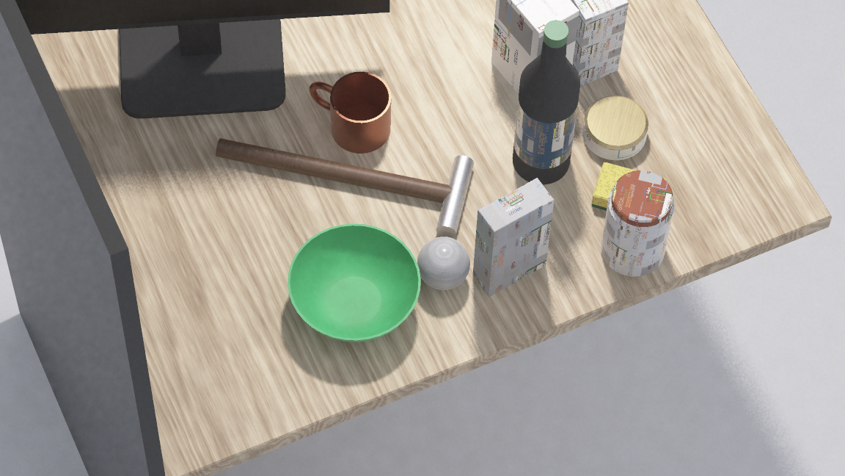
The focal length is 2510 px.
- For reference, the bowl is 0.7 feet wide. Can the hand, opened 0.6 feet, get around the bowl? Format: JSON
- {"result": false}
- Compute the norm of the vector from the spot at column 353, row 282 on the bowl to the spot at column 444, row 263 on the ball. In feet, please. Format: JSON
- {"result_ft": 0.6}
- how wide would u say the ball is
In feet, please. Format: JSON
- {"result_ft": 0.3}
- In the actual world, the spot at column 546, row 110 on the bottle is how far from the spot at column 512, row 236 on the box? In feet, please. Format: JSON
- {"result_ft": 0.7}
